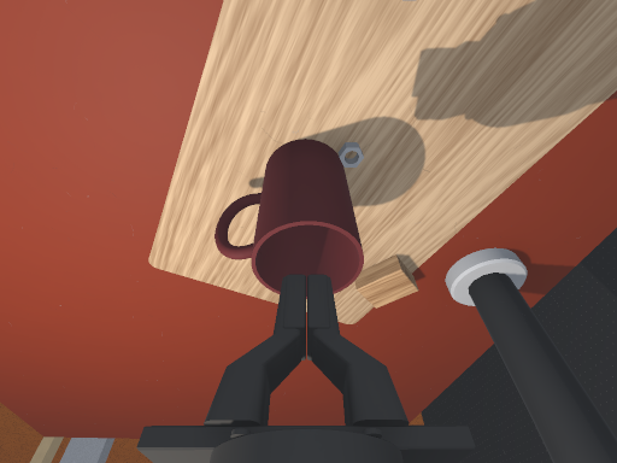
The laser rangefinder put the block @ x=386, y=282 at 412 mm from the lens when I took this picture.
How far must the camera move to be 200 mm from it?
212 mm
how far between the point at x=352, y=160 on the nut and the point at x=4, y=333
647 mm
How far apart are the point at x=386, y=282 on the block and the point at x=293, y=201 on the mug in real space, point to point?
237 mm
